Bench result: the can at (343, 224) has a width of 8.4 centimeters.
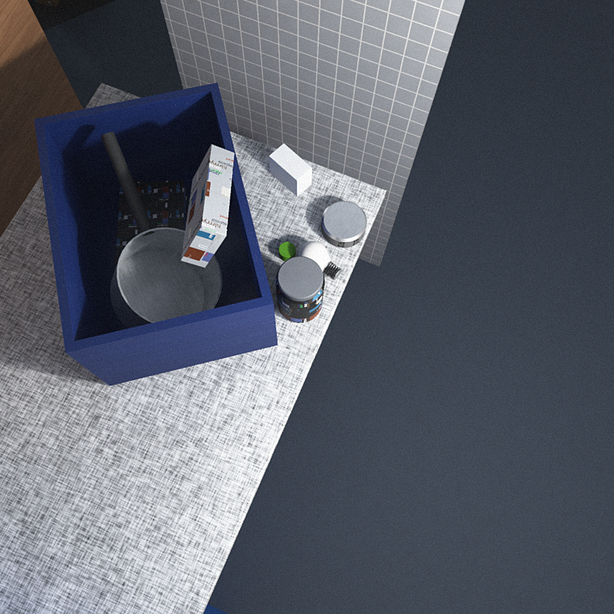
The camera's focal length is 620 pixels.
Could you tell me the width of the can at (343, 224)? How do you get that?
Physical size ≈ 8.4 cm, as given
Answer: 8.4 cm
